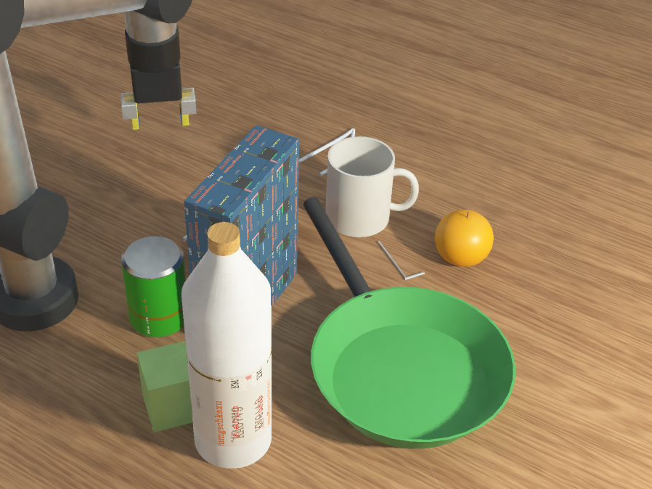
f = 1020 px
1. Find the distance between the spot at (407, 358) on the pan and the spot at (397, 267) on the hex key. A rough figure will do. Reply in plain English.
Taking depth into account, the spot at (407, 358) on the pan and the spot at (397, 267) on the hex key are 16 centimetres apart.
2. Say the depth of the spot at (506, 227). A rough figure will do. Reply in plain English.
The distance from the camera to the spot at (506, 227) is 145 centimetres.
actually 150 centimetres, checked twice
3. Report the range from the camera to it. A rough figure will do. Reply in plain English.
The spot at (506, 227) sits 150 centimetres from the camera.
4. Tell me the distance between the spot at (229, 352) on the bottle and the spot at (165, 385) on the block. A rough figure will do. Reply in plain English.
The direct distance between the spot at (229, 352) on the bottle and the spot at (165, 385) on the block works out to 16 centimetres.
